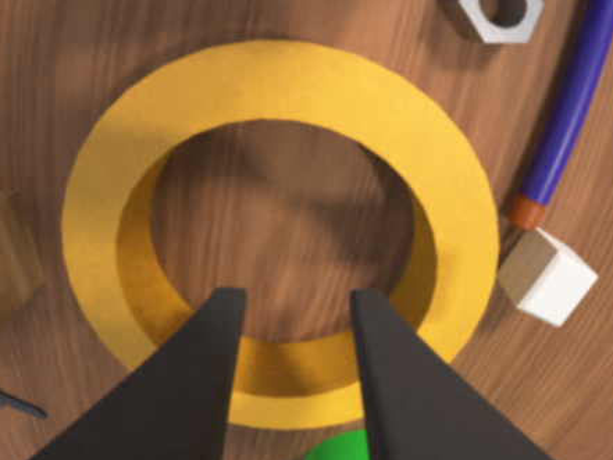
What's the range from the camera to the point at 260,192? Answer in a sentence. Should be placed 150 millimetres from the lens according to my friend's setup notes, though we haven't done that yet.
The camera sees the point at 260,192 at a depth of 108 millimetres.
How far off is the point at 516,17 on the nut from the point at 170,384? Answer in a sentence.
Going straight from the point at 516,17 on the nut to the point at 170,384 covers 107 millimetres.
